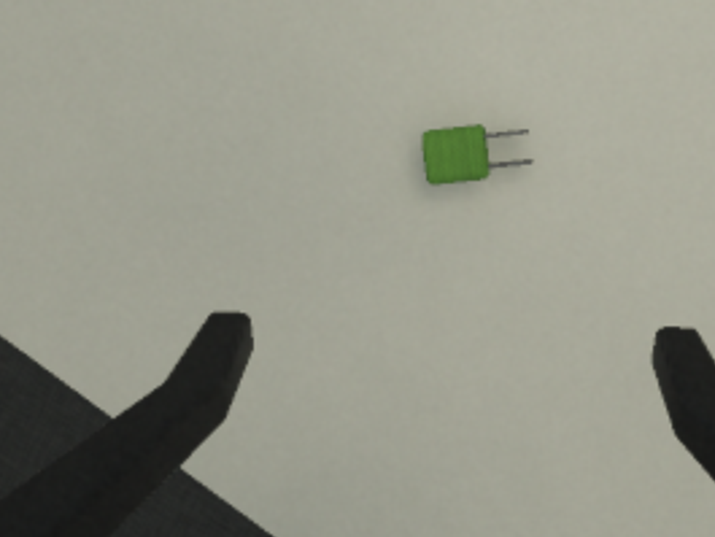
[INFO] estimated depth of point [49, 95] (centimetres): 35.5
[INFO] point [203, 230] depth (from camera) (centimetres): 35.1
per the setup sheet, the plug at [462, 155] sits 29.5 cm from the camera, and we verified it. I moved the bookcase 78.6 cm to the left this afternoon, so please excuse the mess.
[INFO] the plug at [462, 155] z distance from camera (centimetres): 29.5
